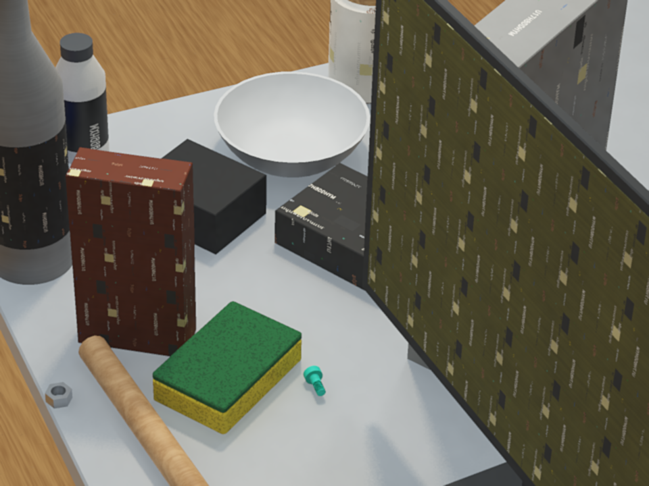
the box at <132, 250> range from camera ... 159 centimetres.
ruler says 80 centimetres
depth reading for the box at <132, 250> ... 80 centimetres.
